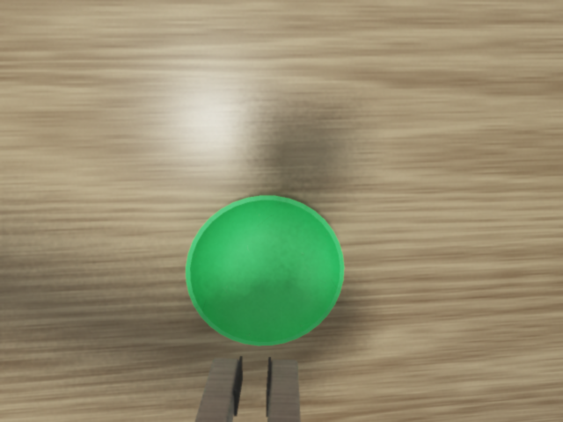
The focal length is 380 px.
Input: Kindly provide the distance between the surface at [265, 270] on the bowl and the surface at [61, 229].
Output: Roughly 0.15 m.
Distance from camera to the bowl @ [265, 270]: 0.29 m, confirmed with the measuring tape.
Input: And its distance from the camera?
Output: 0.29 m.
